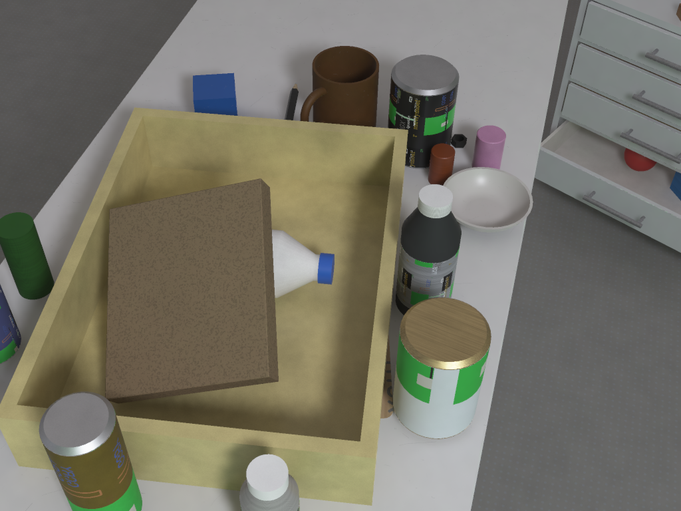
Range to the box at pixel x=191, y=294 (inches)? 30.3 inches
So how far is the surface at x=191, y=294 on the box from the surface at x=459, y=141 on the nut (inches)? 16.3 inches
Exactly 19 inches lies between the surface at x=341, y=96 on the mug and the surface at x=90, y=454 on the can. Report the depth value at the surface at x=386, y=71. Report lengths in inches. 41.1 inches
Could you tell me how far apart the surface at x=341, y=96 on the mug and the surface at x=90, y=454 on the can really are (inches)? 19 inches
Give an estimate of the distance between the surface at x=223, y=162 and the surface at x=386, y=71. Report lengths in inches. 10.1 inches
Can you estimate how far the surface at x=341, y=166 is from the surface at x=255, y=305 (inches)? 9.9 inches
